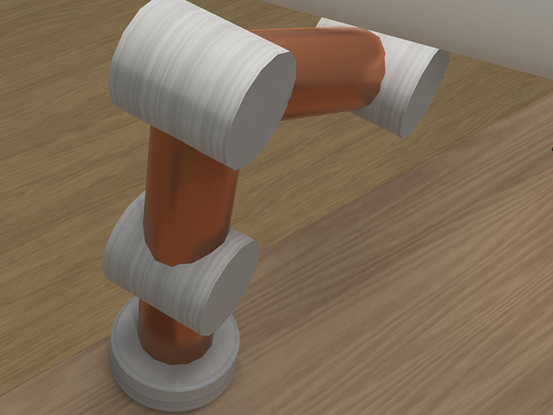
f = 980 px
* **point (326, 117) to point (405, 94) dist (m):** 1.36
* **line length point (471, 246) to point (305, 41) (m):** 0.35
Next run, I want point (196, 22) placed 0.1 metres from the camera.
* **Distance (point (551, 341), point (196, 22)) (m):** 0.44
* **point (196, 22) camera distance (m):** 0.53
